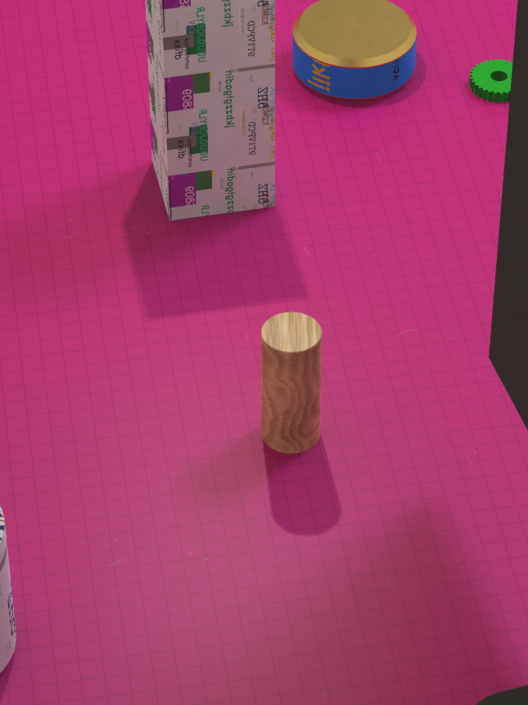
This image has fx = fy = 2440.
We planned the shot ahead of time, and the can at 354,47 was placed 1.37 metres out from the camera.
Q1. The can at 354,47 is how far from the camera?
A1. 1.37 metres

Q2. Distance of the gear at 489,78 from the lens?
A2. roughly 1.39 metres

